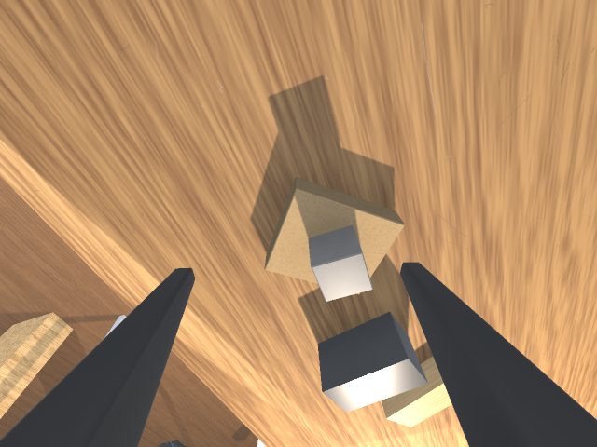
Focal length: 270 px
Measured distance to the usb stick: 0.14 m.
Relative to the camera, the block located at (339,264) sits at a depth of 0.2 m.
